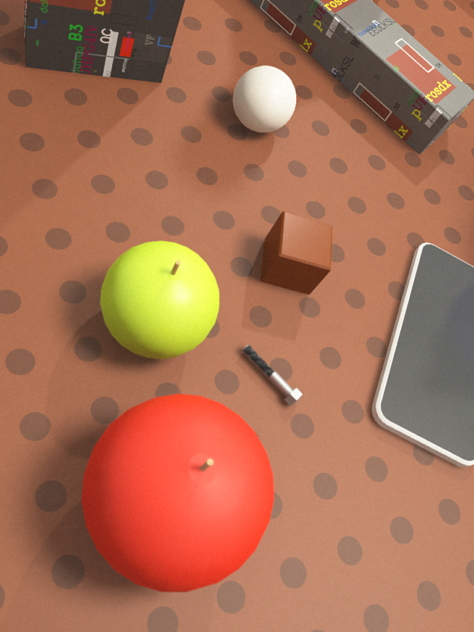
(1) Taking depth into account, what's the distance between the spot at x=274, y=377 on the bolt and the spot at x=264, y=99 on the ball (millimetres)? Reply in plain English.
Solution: Between the spot at x=274, y=377 on the bolt and the spot at x=264, y=99 on the ball, the distance is 183 mm.
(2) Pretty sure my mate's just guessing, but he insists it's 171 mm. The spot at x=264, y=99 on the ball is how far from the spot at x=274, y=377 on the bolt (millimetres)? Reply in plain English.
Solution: Taking depth into account, the spot at x=274, y=377 on the bolt and the spot at x=264, y=99 on the ball are 183 mm apart.
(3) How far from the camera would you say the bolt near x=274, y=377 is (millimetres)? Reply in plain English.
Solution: Relative to the camera, the bolt near x=274, y=377 sits at a depth of 354 mm.
